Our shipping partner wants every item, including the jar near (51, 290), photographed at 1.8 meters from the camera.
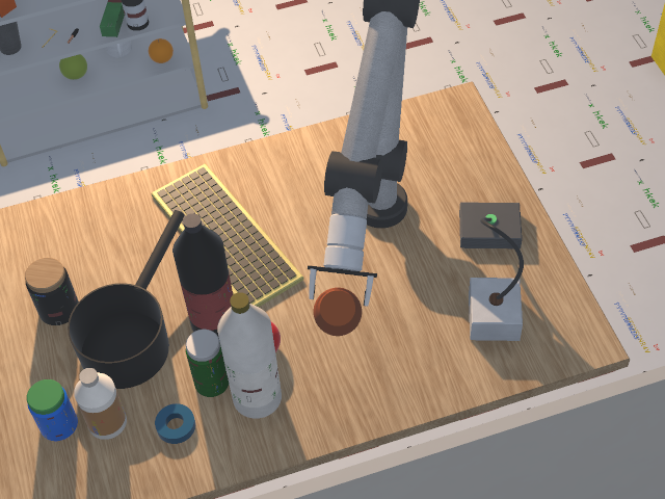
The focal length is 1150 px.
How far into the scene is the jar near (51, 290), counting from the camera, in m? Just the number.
2.09
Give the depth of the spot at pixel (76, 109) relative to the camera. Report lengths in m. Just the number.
3.47
